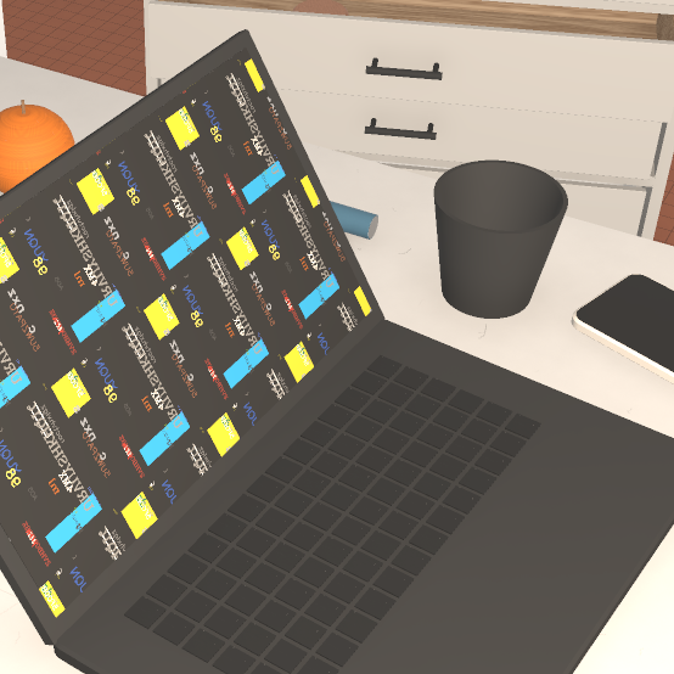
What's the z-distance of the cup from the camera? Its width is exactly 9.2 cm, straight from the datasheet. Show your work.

True size ~ 9.2 cm (as stated)
Edges: (438, 239), (554, 239)
Size in the image = 554 - 438 = 116 px
Focal length ~ 1500 px
Distance from the camera = focal length * true size / size in the image = 1500 * 9.2 / 116 = 119.0 cm
